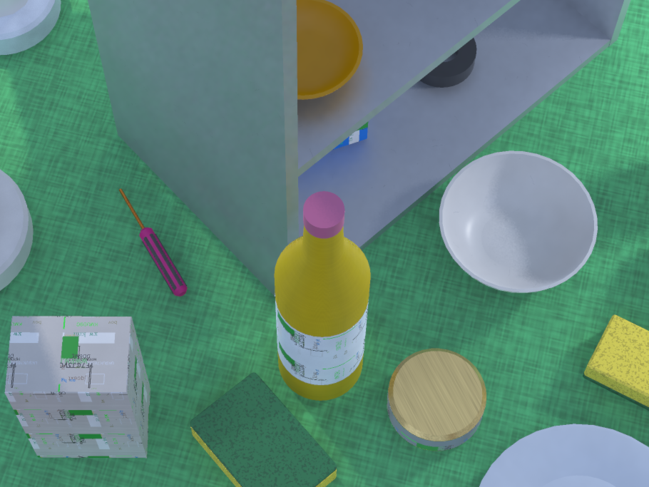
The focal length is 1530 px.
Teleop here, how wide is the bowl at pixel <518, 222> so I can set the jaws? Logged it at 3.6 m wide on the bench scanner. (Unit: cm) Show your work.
3.6 m can't be right, so I'll go by the picture.
Depth ≈ 138.3 cm
Endpoints: (439, 222), (597, 222)
Size in pixels = 597 - 439 = 158 px
Physical size = depth × size in pixels / focal length = 138.3 × 158 / 1530 = 14.3 cm
